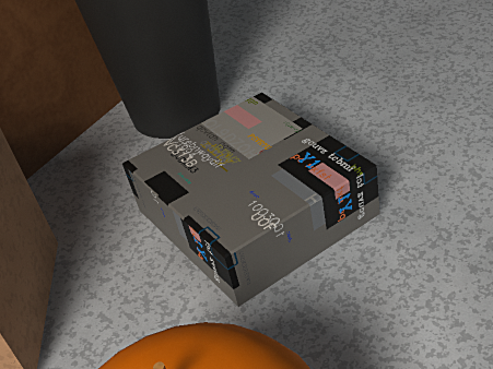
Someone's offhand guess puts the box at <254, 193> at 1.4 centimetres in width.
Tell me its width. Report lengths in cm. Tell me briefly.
Width-wise, the box at <254, 193> comes in at 8.1 centimetres.
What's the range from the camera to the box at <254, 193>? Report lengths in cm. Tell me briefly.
The z-distance from the camera to the box at <254, 193> is 28.5 centimetres.
